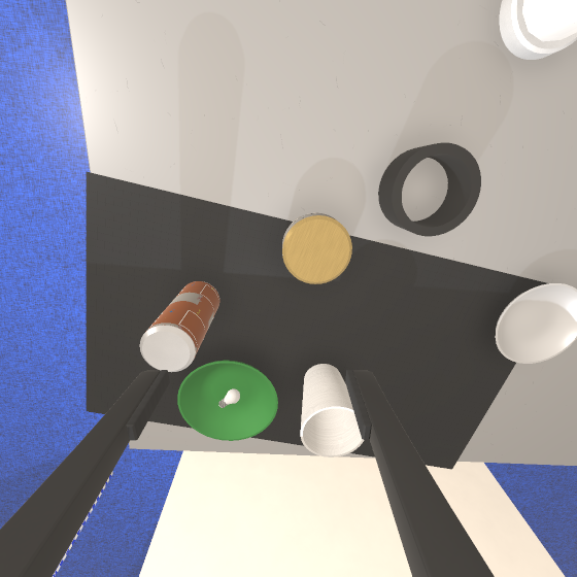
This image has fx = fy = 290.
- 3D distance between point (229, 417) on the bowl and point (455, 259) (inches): 16.2
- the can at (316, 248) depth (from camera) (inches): 13.8
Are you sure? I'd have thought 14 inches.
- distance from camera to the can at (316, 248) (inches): 13.8
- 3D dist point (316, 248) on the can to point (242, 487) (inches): 30
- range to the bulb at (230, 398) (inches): 17.3
